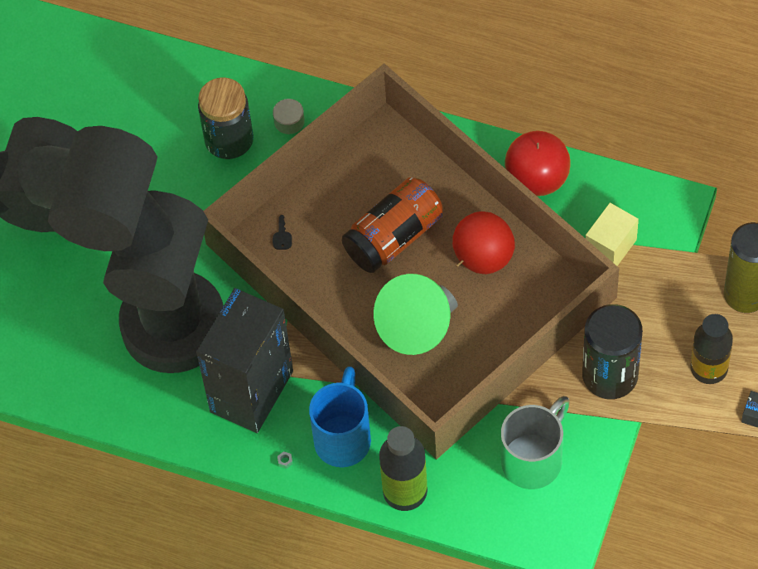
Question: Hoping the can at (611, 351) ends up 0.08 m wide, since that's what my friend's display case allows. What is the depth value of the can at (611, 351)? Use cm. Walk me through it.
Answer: True size: about 6.4 cm
Endpoints: (583, 349), (639, 354)
Size in the image = sqrt((639 - 583)^2 + (354 - 349)^2) = 56 px
Focal length: about 2690 px
Depth = focal length * true size / size in the image = 2690 * 6.4 / 56 = 307.4 cm
